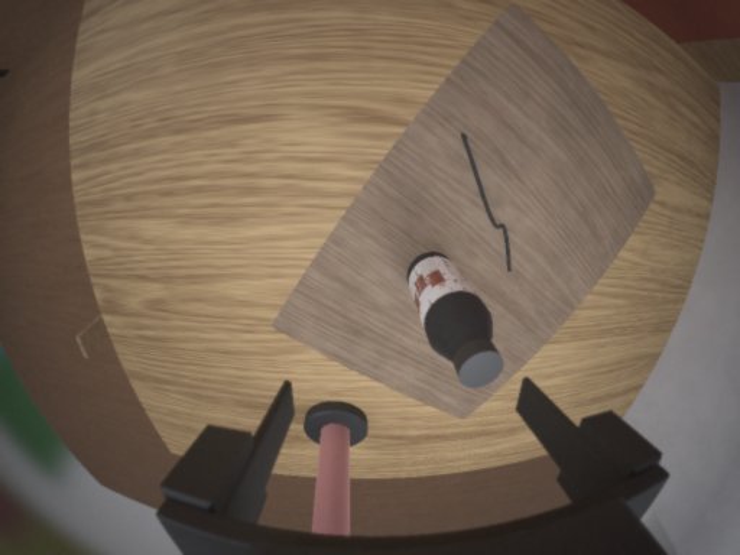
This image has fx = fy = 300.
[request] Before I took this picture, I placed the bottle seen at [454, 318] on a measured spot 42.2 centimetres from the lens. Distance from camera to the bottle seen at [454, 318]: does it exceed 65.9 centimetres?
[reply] No.
